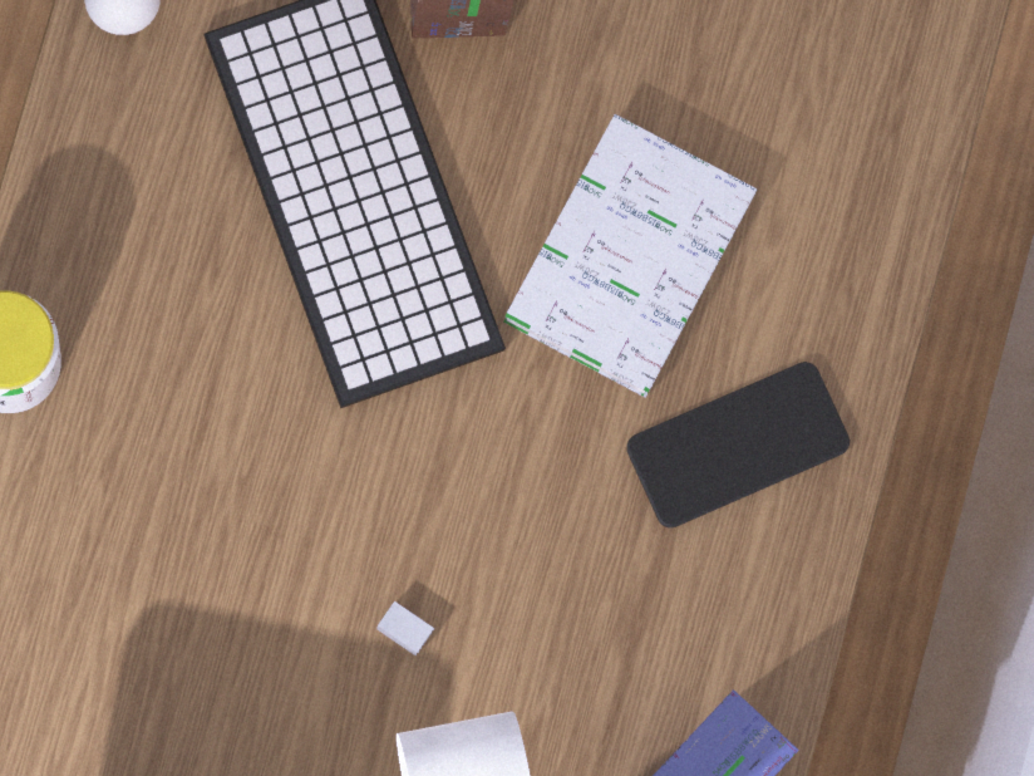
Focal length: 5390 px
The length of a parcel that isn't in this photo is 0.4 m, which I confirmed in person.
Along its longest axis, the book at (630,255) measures 0.18 m.
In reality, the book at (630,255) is 0.12 m wide.
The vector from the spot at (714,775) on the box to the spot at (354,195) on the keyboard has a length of 0.53 m.
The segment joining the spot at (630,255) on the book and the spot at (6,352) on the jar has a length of 0.47 m.
